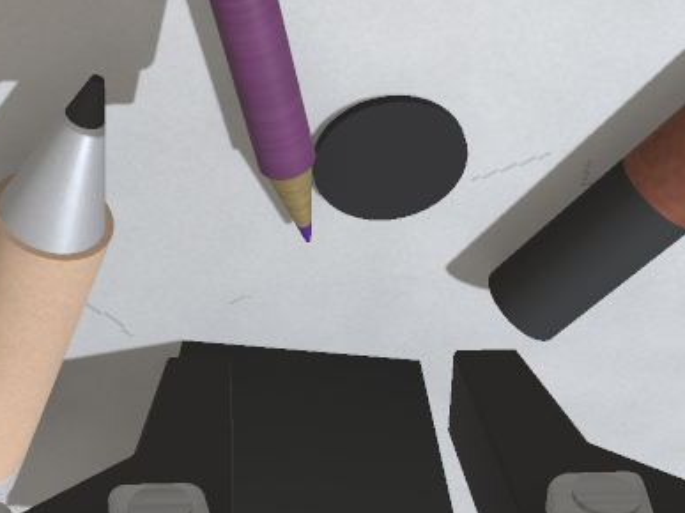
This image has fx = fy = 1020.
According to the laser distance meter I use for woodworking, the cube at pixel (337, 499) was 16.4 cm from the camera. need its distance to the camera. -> 16.4 cm
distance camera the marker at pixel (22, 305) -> approx. 14.1 cm
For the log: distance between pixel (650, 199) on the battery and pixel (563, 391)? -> approx. 6.3 cm
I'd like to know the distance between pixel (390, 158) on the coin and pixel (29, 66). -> approx. 5.3 cm
